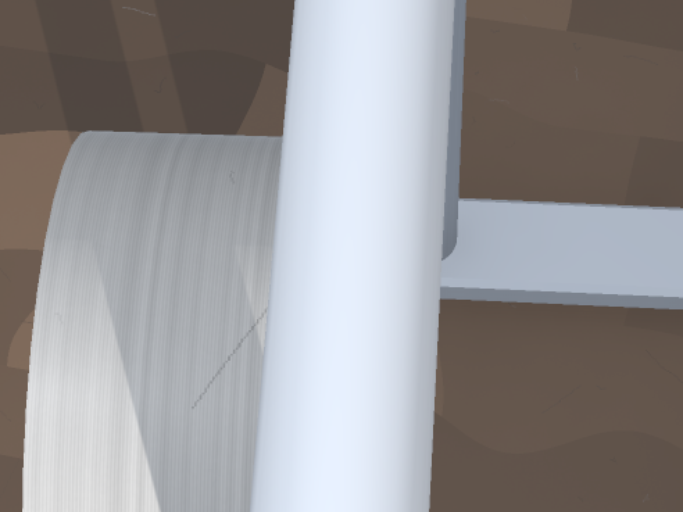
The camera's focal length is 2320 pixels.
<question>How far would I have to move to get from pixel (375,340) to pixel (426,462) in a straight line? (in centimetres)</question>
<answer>Roughly 1.3 cm.</answer>
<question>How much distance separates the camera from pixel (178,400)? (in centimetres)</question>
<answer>The camera is 31.8 cm from pixel (178,400).</answer>
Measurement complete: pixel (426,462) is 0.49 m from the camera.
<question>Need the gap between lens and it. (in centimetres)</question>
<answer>It's 49 cm away.</answer>
